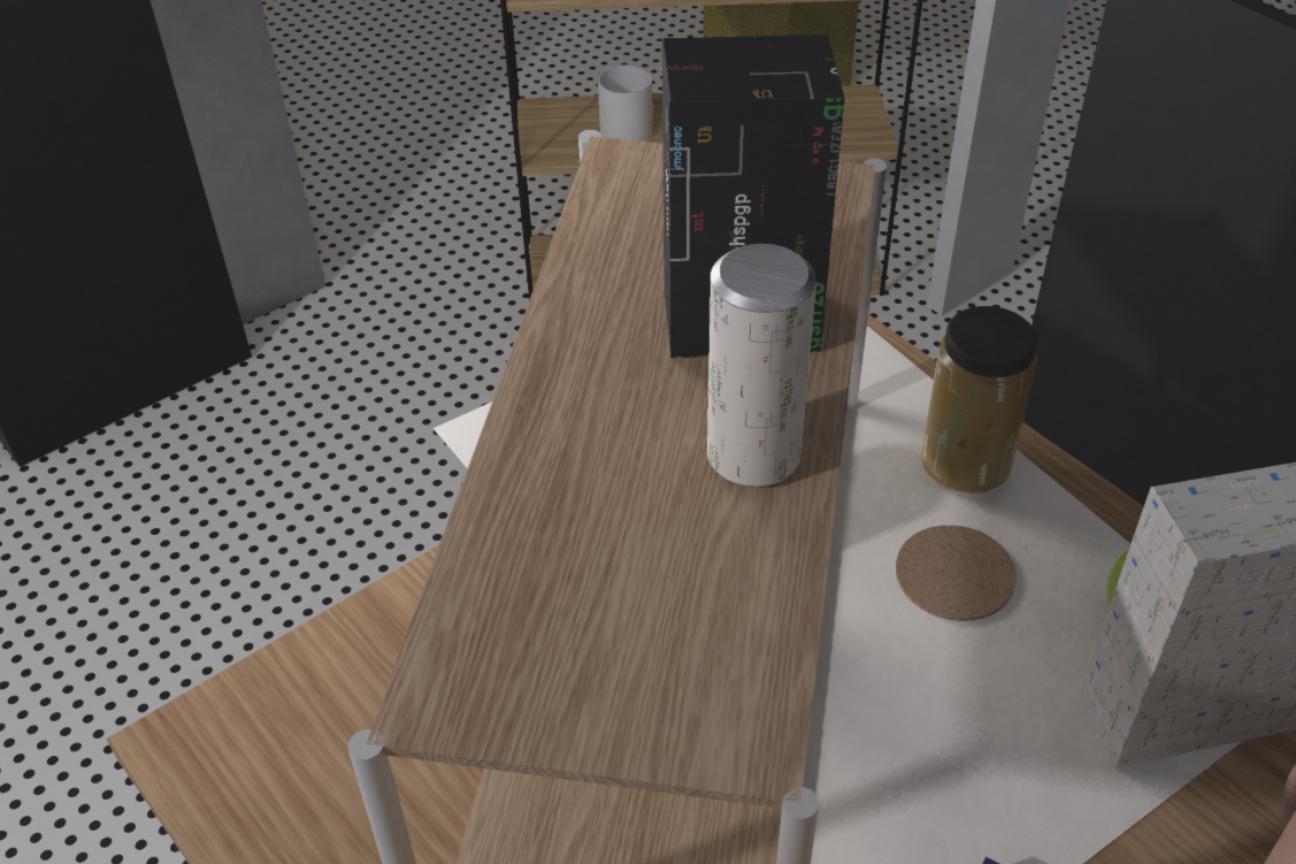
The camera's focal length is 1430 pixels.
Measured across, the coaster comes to 4 inches.
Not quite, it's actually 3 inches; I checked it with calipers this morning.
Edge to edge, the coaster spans 3 inches.
